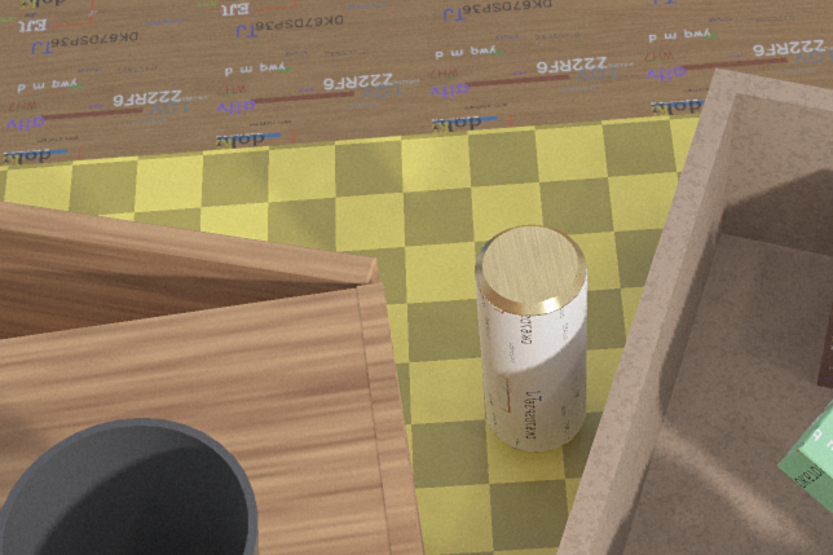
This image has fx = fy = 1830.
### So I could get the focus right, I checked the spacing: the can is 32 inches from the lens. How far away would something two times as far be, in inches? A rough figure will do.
64

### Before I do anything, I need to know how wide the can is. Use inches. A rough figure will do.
2

